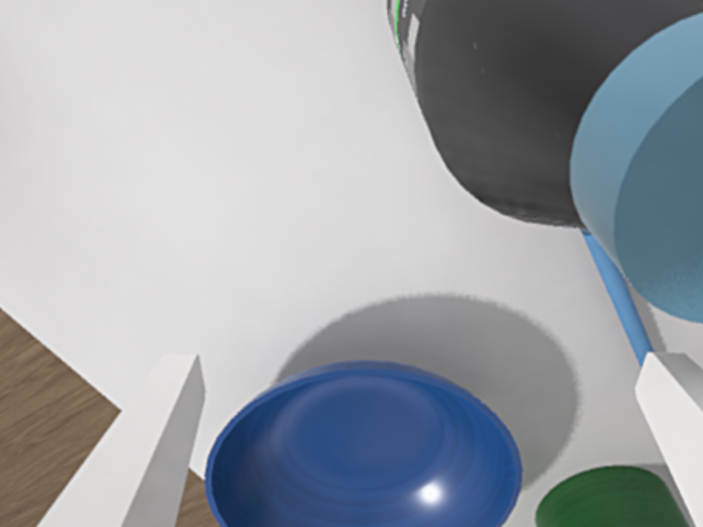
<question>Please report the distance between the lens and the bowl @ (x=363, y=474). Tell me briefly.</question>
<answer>Somewhere near 30.6 cm.</answer>
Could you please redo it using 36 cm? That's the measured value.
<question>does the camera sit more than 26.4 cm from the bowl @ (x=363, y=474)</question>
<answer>Yes.</answer>
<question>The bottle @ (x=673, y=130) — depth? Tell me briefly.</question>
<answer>It's 6 cm away.</answer>
